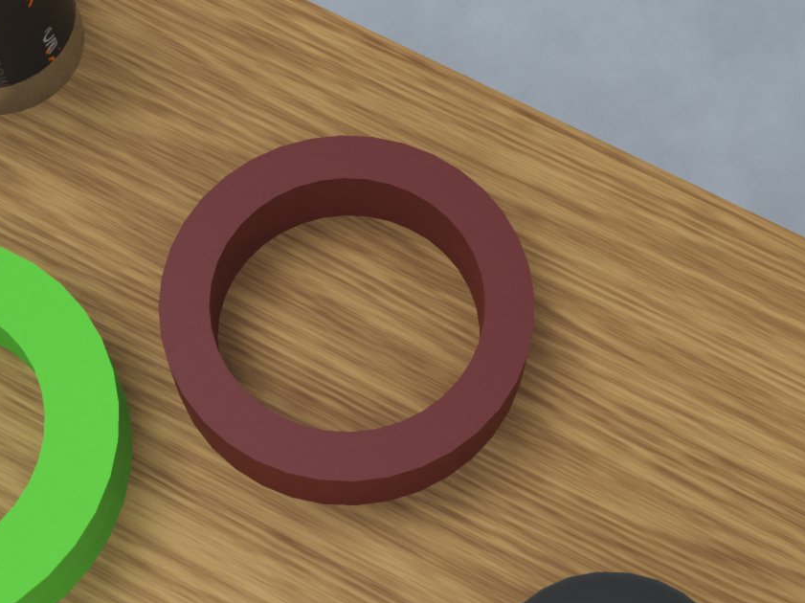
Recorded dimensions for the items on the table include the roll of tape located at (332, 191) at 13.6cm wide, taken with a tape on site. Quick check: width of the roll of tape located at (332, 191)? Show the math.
Real size: about 13.6 cm (your figure)
Answer: 13.6 cm
